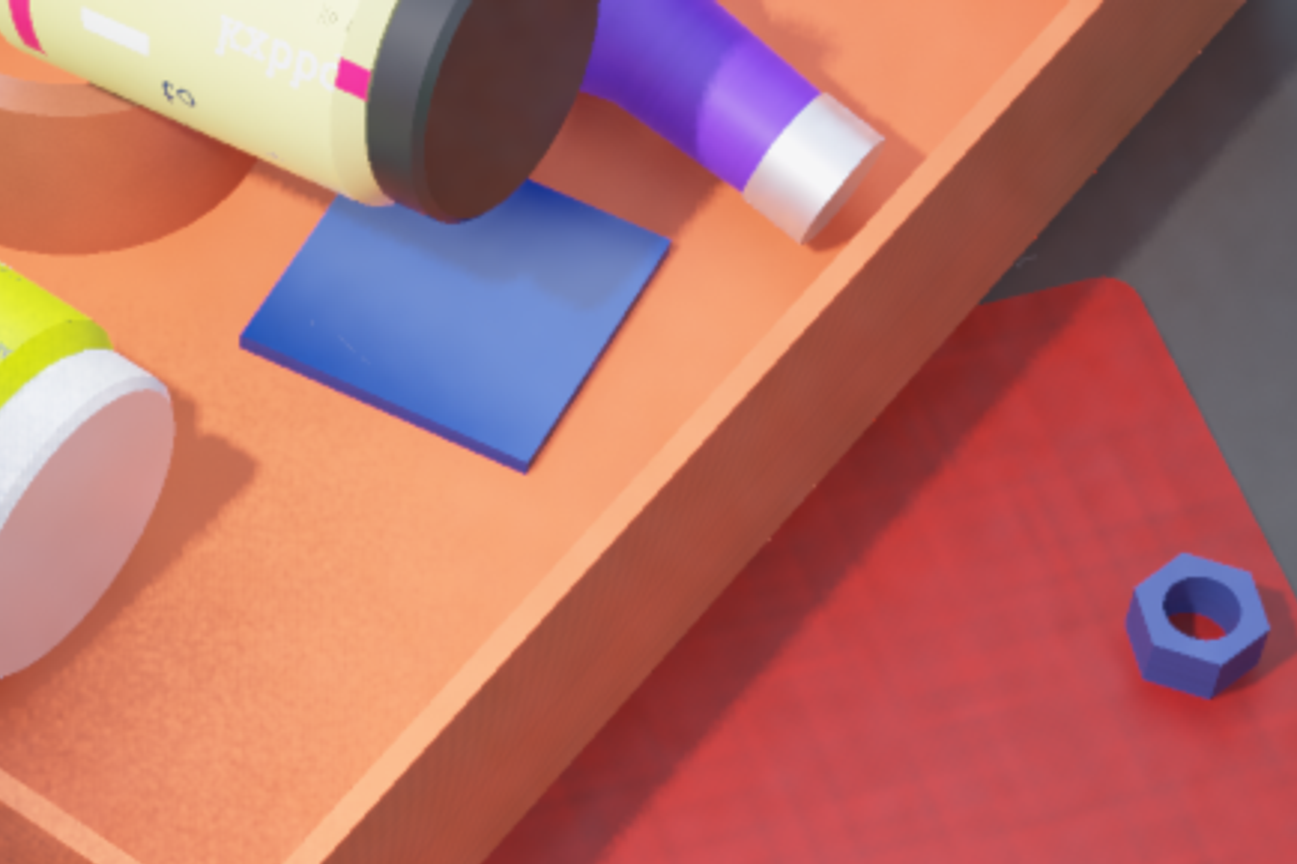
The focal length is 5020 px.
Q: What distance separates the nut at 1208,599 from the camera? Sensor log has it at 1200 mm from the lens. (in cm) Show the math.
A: Depth = 120.0 cm (as stated)
There's nothing to calculate: the depth is 120.0 cm.
